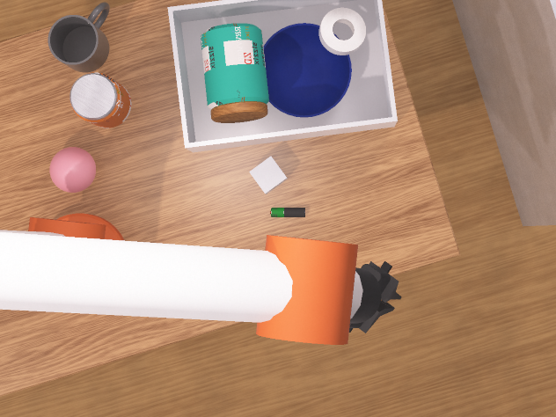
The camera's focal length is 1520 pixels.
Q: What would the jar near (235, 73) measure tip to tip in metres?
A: 0.14
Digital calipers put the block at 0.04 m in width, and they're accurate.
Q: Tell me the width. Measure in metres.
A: 0.04
